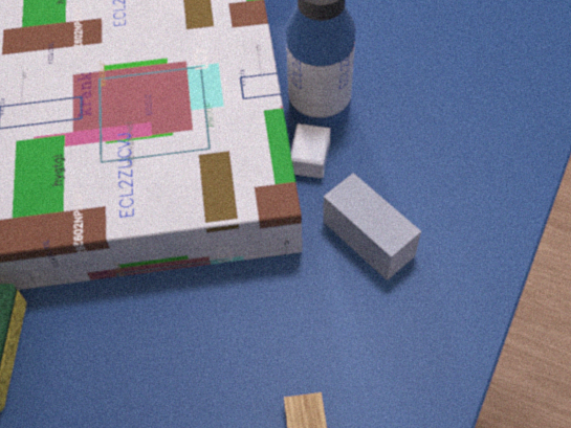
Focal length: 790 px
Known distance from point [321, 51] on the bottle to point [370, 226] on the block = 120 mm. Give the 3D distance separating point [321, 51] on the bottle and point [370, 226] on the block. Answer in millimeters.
120 mm

